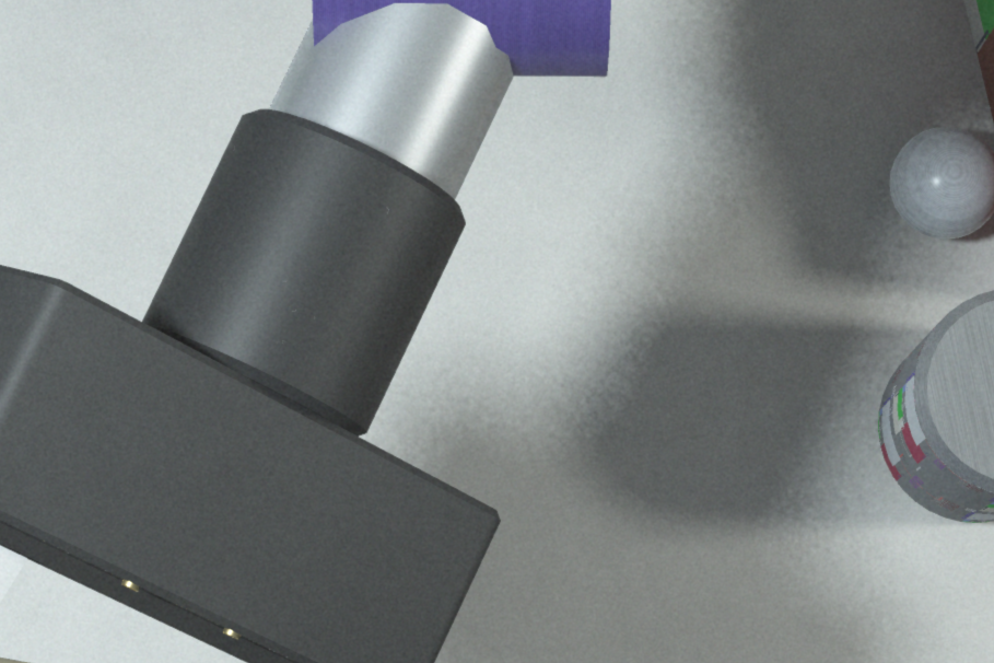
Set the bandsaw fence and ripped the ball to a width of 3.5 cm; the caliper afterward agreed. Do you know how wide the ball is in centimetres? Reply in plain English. The span of the ball from edge to edge is 3.5 cm.
